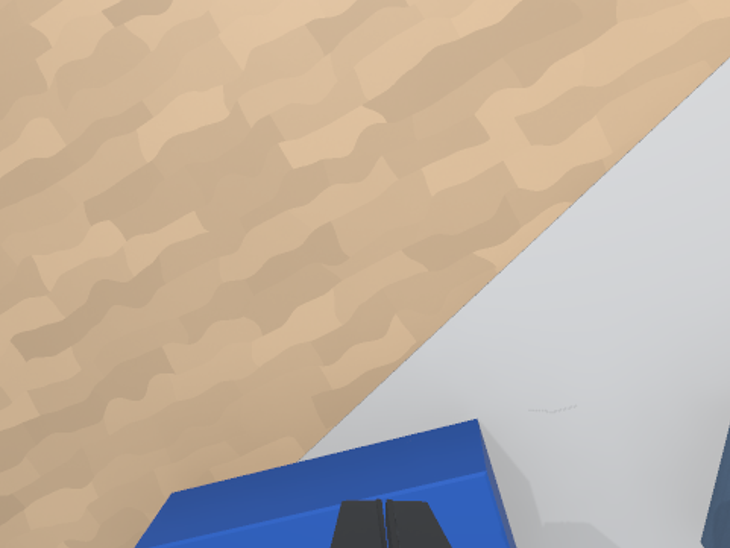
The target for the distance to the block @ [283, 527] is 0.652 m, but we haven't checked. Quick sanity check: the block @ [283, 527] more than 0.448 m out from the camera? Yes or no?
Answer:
no
